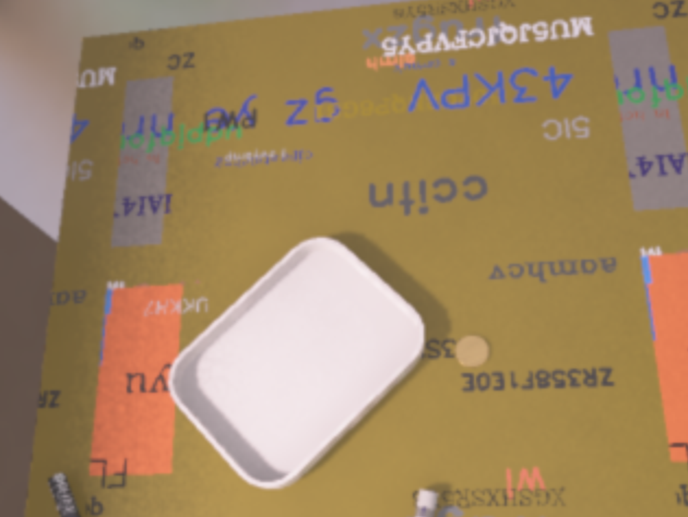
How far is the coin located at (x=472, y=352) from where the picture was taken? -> around 36.1 cm
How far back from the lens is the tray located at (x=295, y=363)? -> around 37.1 cm
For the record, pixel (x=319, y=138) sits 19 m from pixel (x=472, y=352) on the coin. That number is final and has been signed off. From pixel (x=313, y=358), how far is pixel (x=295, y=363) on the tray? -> around 1.1 cm
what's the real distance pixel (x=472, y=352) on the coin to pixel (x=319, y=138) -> Roughly 18.6 cm. The 19 m figure must have the wrong number or unit.
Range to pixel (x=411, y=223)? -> around 40.7 cm
